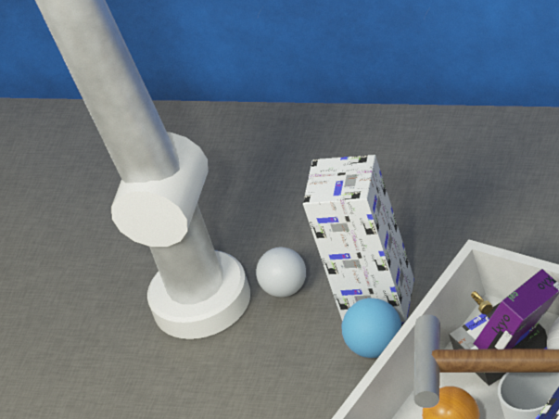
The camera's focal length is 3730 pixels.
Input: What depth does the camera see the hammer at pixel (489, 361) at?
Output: 13 feet
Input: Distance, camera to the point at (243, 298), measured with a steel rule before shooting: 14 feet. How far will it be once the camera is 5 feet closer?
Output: 9 feet
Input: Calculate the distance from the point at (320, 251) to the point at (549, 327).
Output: 1 foot
